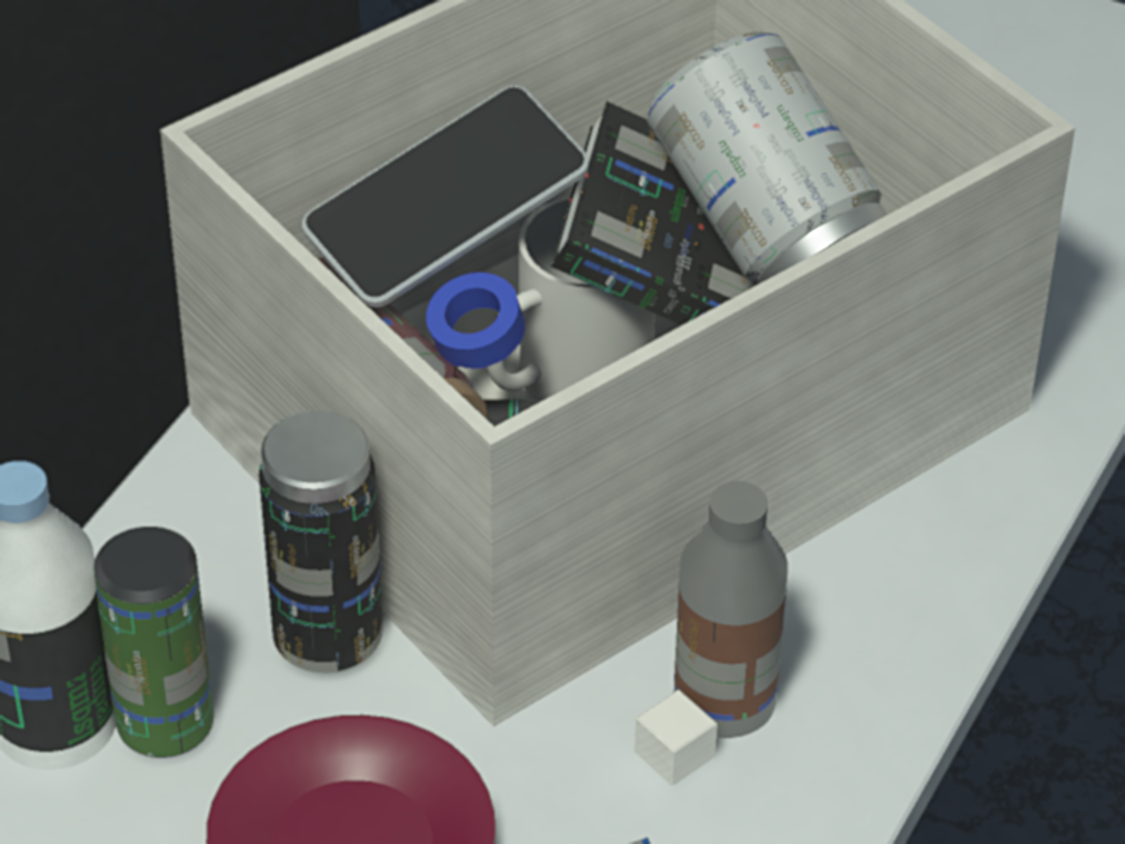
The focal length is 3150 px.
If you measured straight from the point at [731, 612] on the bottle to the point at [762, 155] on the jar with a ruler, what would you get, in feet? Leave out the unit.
0.9
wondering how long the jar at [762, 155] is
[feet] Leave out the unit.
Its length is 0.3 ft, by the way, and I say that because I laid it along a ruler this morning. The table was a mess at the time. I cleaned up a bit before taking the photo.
0.3
